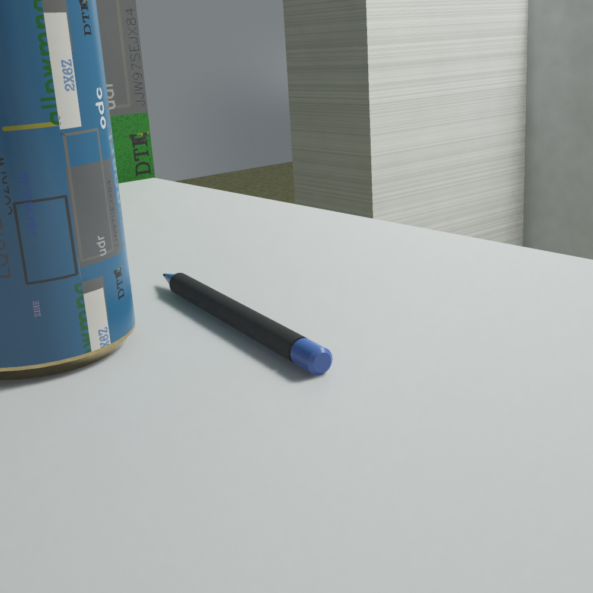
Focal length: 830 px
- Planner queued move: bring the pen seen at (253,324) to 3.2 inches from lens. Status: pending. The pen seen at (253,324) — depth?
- approximately 8.8 inches
